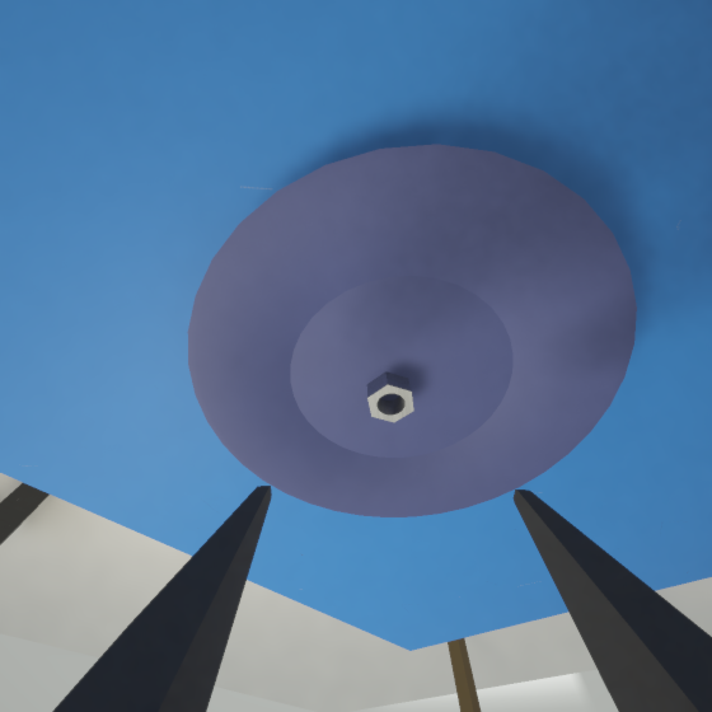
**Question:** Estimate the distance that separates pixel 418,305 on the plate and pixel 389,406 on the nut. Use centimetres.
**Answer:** 5 cm

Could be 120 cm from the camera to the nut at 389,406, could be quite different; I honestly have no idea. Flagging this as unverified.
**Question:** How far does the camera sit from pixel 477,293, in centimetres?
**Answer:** 11.1 cm

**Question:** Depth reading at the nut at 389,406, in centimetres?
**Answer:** 13.6 cm

